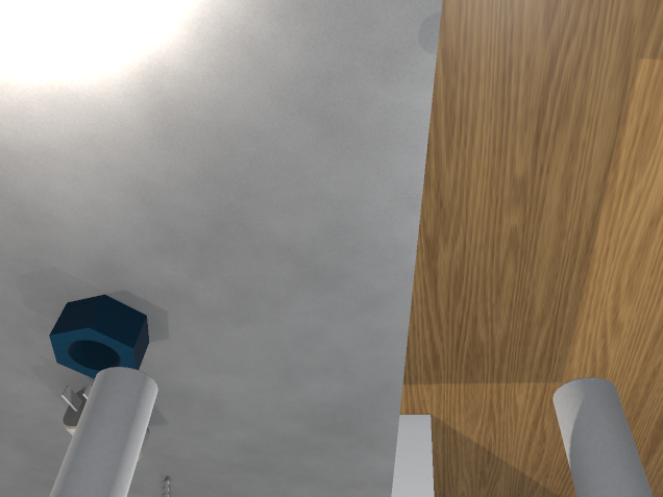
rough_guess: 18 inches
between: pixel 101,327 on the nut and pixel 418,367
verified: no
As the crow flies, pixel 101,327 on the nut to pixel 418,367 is 63 inches.
